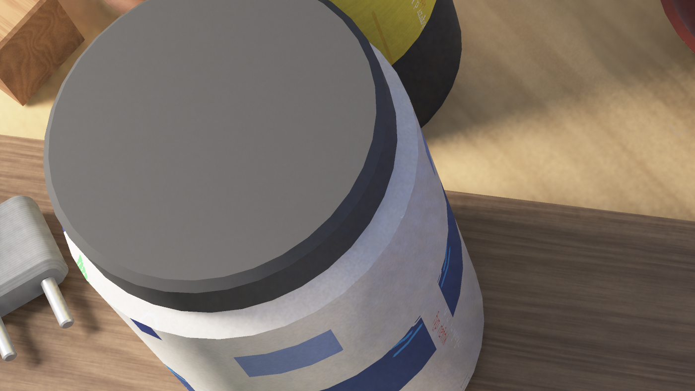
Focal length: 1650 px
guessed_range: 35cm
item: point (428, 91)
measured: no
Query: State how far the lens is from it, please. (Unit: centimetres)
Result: roughly 48cm
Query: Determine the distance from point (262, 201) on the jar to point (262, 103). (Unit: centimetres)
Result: roughly 2cm
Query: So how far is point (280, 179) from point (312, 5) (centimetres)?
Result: roughly 4cm
